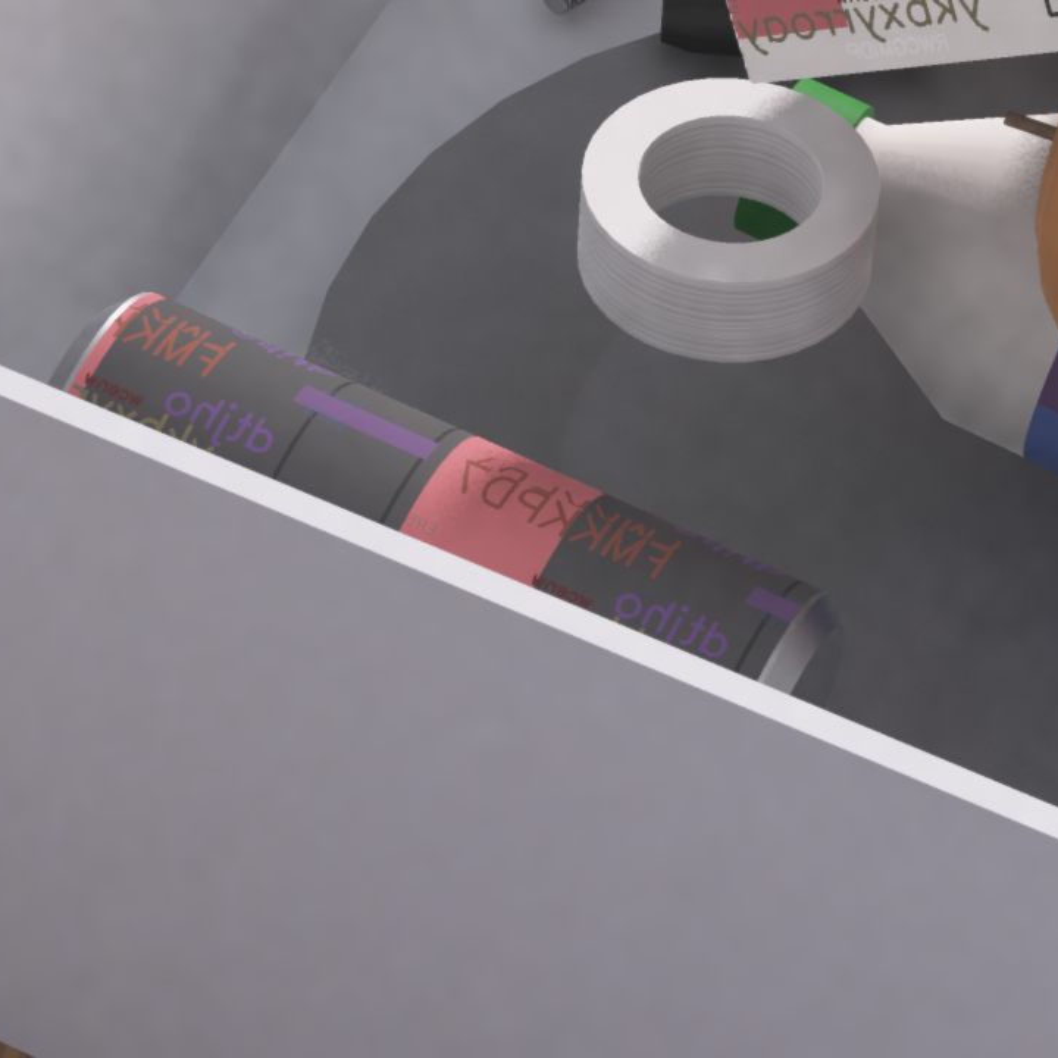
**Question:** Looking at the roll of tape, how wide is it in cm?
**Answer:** 5 centimetres

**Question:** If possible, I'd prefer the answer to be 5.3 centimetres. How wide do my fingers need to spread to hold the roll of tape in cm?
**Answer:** 5 centimetres

